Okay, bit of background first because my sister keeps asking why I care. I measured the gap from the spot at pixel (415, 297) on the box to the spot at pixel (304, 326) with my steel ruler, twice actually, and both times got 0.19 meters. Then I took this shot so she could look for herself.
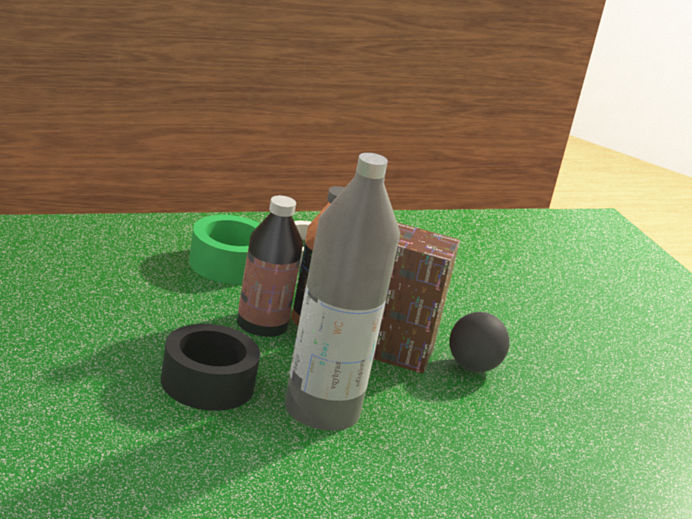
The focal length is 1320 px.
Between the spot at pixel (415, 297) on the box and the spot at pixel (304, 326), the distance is 0.19 meters.
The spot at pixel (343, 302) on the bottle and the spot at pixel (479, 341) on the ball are 0.26 meters apart.
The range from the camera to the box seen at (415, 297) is 1.57 meters.
